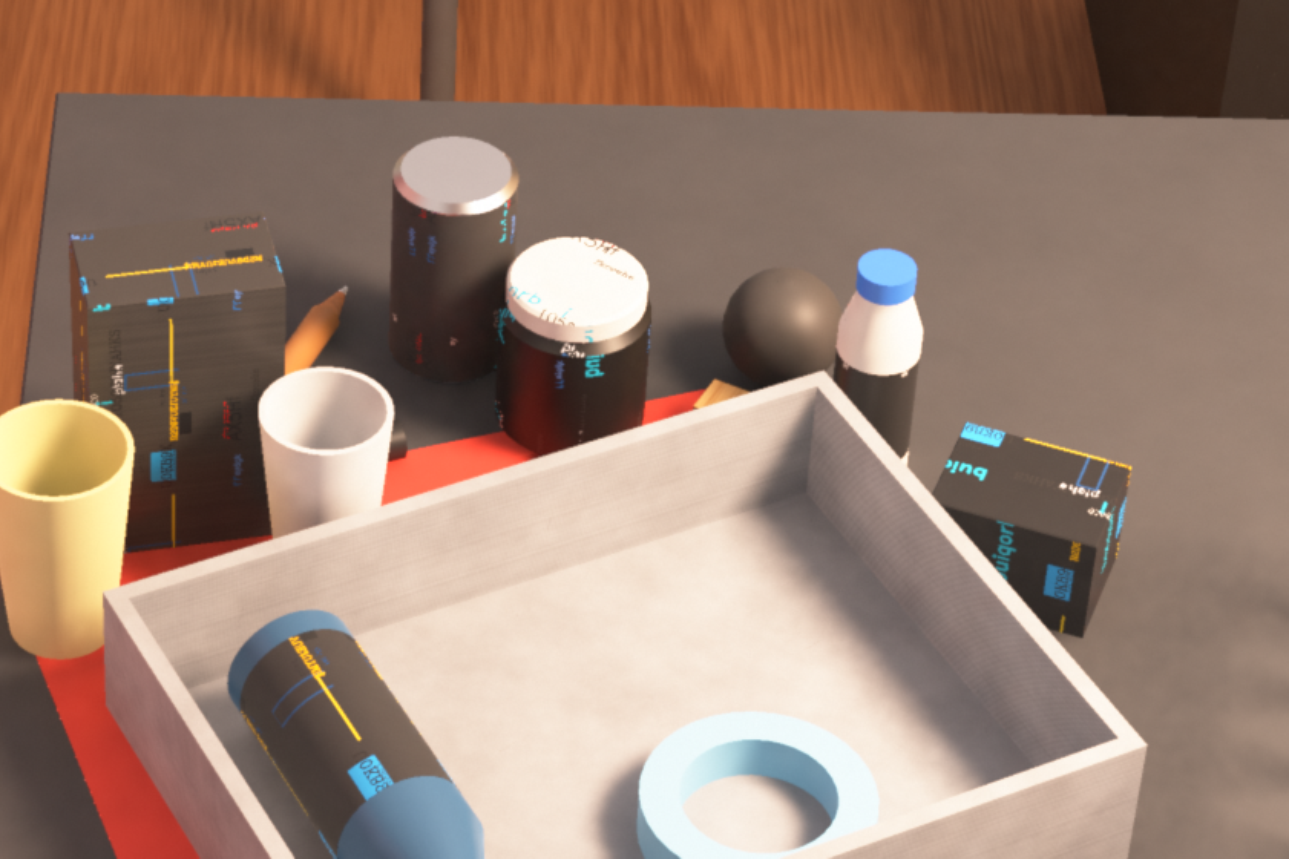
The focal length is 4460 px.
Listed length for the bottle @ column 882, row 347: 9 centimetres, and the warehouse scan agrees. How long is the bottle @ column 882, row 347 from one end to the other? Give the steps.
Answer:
Real size = 9.0 cm (from the question)
Answer: 9.0 cm
